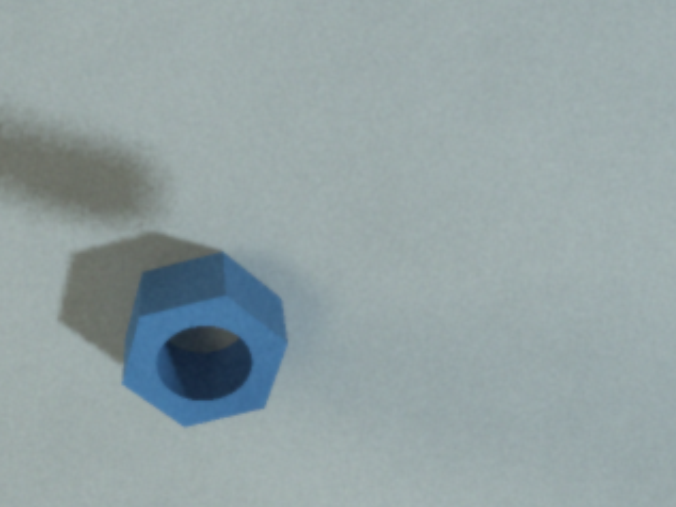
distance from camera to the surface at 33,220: 17.2 centimetres.
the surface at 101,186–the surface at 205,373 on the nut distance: 4 centimetres.
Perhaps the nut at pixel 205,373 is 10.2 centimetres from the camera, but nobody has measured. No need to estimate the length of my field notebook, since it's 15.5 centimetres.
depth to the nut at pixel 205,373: 18.7 centimetres.
